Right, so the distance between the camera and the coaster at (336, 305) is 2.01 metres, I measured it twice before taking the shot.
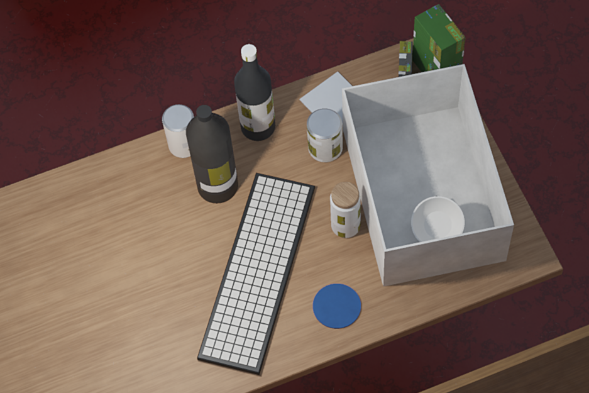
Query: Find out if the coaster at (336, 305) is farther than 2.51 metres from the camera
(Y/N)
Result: N
